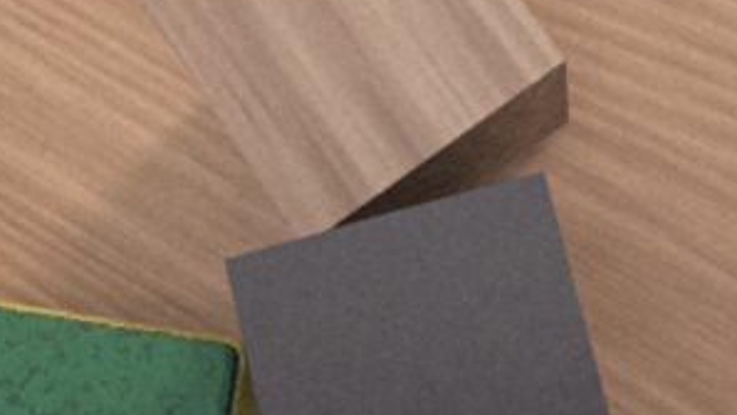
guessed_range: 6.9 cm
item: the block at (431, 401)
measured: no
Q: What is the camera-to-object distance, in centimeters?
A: Roughly 14.9 cm
